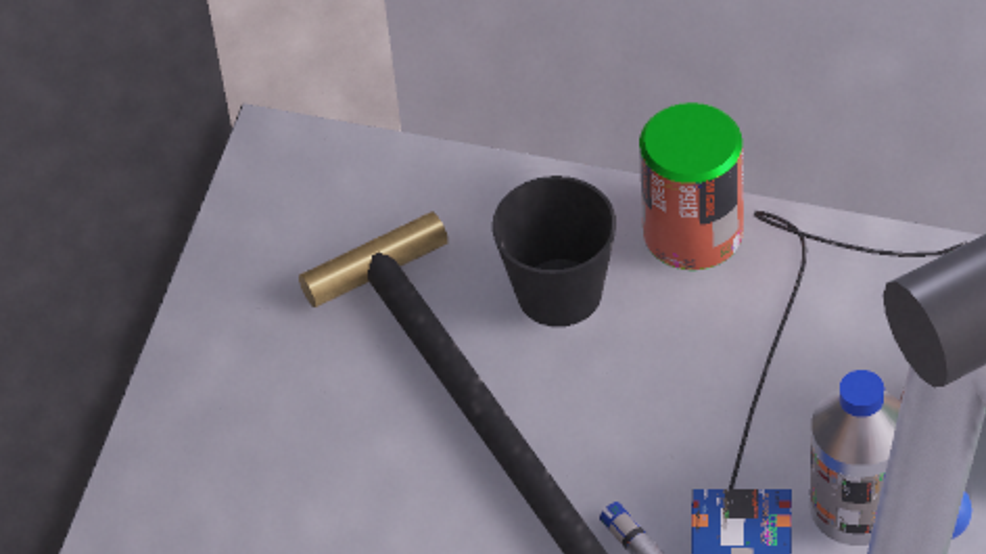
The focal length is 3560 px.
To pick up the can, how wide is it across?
0.07 metres
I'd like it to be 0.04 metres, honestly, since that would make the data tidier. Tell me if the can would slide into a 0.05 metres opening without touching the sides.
no
